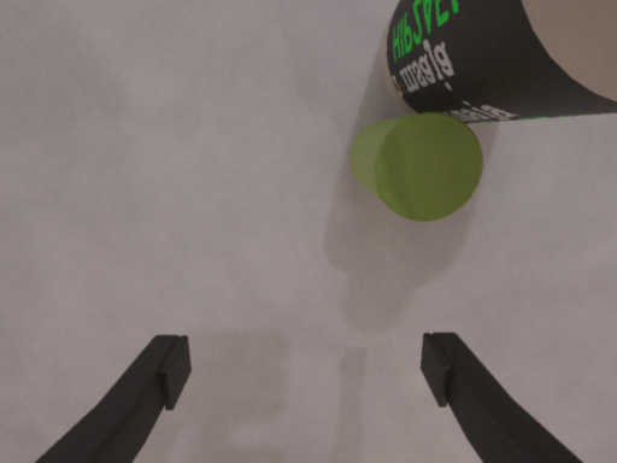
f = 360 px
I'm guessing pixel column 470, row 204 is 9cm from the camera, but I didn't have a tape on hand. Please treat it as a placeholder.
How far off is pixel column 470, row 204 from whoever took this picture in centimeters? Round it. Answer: 19
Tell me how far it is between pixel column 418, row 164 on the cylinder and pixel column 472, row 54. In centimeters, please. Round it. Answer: 3
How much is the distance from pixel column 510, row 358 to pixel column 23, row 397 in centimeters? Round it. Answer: 29
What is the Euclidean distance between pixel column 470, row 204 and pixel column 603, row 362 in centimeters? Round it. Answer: 13
